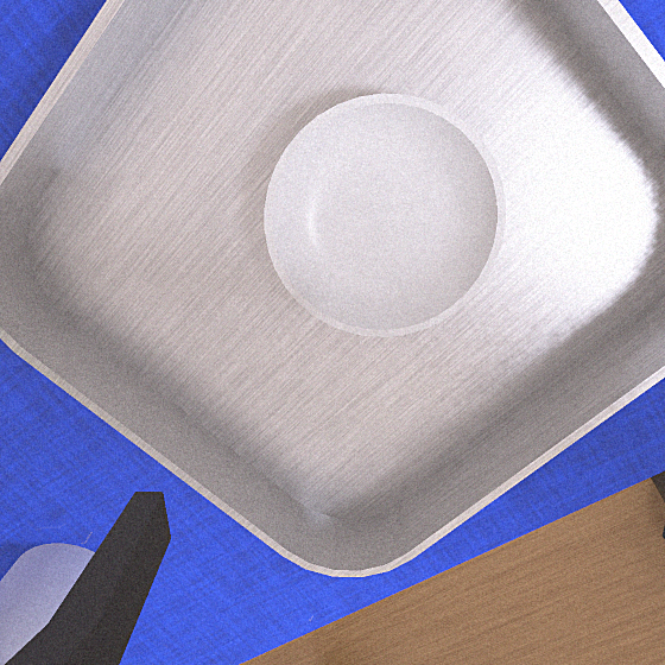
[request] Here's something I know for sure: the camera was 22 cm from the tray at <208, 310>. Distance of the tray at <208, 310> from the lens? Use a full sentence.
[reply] The tray at <208, 310> sits 22 cm from the camera.
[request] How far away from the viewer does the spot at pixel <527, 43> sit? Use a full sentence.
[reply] The range from the camera to the spot at pixel <527, 43> is 17.8 cm.
